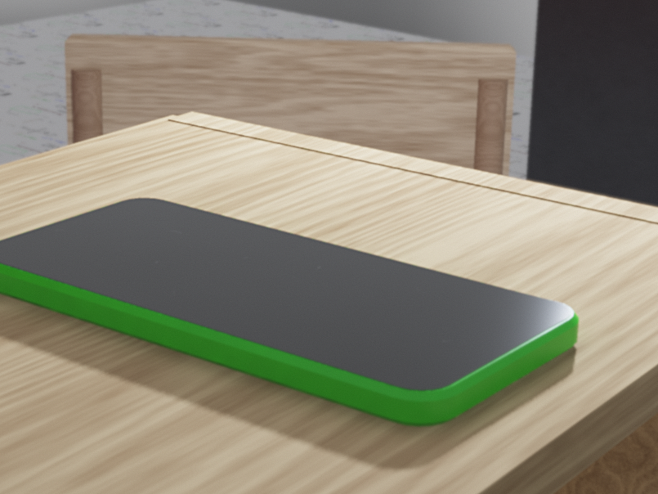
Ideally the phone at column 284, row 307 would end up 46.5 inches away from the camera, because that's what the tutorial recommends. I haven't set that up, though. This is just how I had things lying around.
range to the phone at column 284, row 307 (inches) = 15.3
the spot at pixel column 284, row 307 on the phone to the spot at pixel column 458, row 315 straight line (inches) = 1.6
